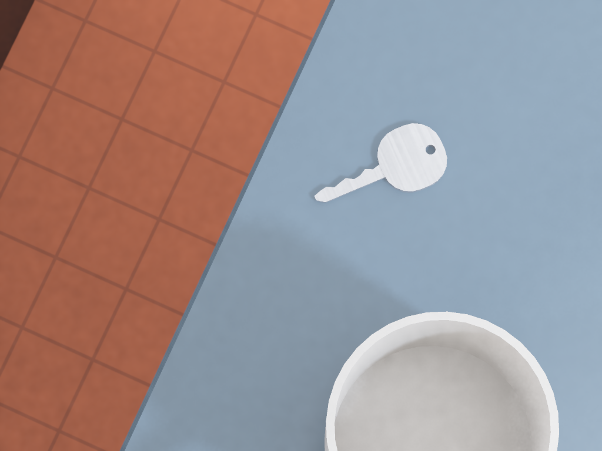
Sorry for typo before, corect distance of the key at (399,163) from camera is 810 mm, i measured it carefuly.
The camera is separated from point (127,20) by 1469 mm.
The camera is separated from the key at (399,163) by 810 mm.
